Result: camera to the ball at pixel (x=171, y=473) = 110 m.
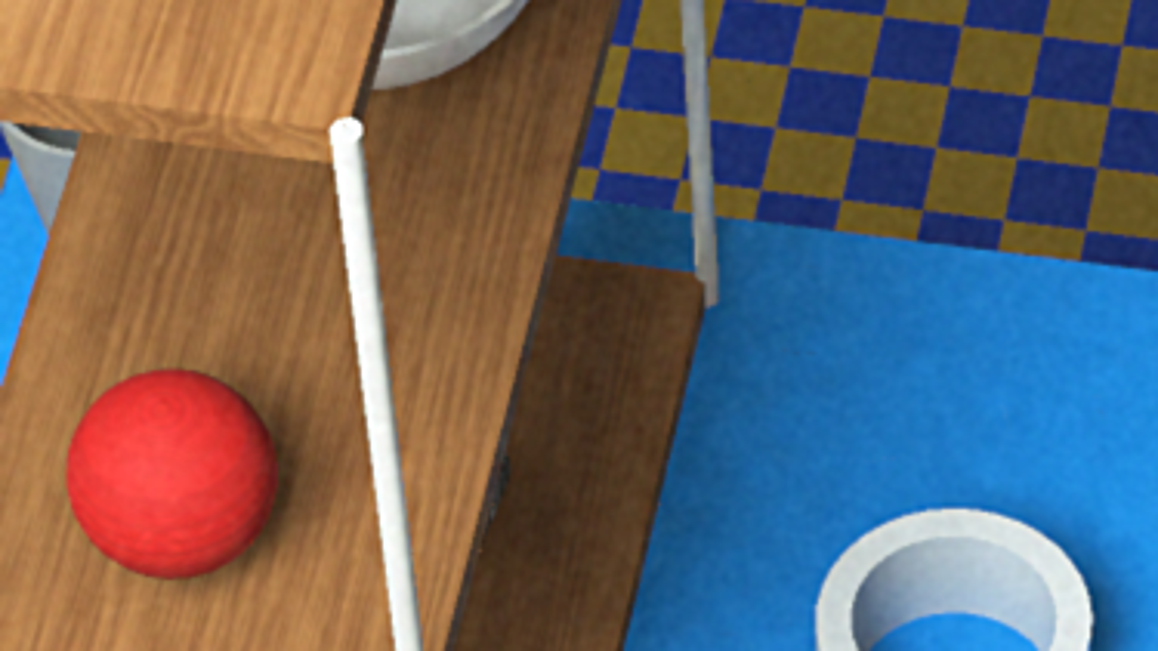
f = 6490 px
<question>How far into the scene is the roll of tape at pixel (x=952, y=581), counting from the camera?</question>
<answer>2.43 m</answer>
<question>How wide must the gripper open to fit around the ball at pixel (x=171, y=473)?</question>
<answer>0.07 m</answer>
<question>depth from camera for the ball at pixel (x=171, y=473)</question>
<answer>It looks closer to 2.02 m, so I'd double-check that 110 m.</answer>
